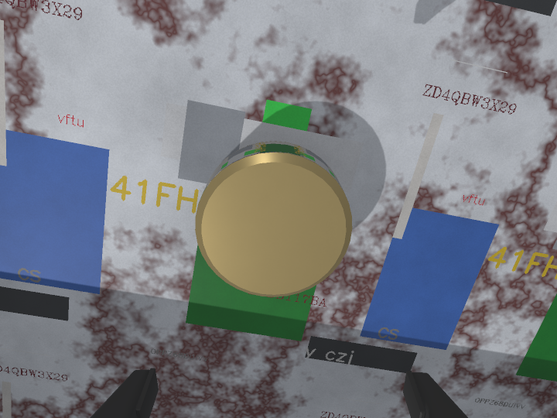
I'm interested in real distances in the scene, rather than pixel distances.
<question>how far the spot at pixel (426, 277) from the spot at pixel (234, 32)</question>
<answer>19 centimeters</answer>
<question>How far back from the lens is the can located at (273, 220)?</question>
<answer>22.4 centimeters</answer>
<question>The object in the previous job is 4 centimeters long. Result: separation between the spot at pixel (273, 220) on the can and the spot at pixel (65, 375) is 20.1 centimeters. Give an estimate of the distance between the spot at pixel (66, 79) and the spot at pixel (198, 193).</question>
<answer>9.4 centimeters</answer>
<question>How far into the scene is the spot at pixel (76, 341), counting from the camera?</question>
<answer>29.1 centimeters</answer>
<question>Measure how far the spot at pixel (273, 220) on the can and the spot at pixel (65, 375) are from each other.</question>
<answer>20.1 centimeters</answer>
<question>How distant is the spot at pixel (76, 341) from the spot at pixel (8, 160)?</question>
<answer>12.8 centimeters</answer>
